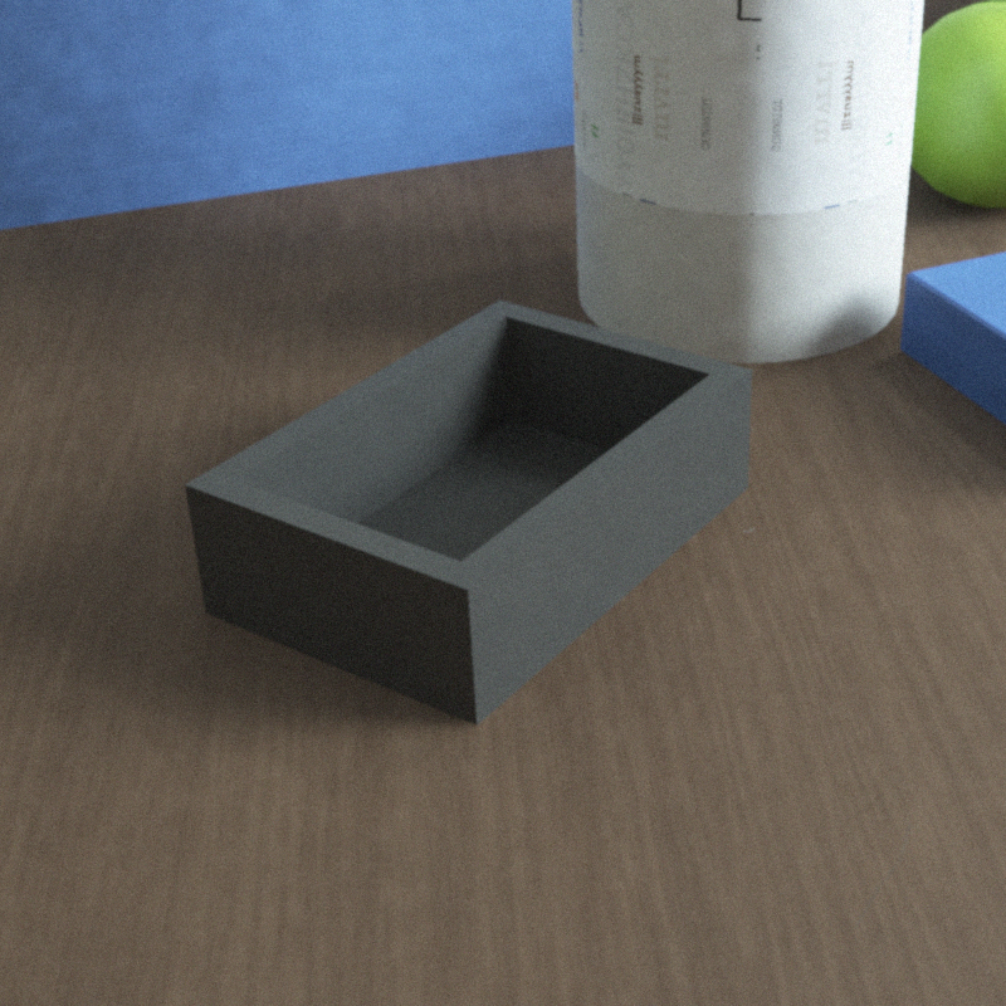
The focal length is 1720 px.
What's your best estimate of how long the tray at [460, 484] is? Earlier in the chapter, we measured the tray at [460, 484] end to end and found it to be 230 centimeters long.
It looks closer to 11.3 centimeters, so I'd double-check that 230 centimeters.
